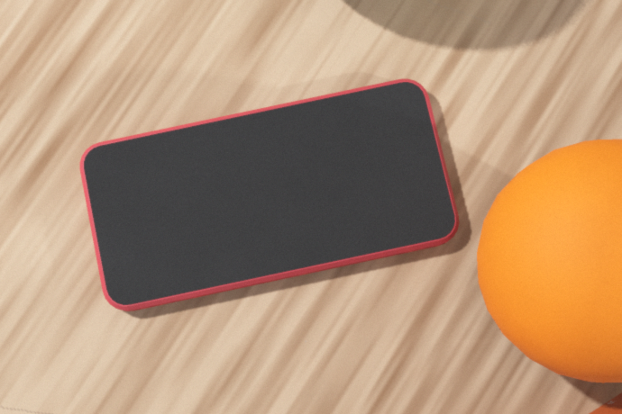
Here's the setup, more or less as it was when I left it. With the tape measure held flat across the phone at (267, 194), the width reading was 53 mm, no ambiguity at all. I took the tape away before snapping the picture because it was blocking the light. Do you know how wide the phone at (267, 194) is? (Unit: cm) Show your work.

True span = 5.3 cm (your figure)
Answer: 5.3 cm
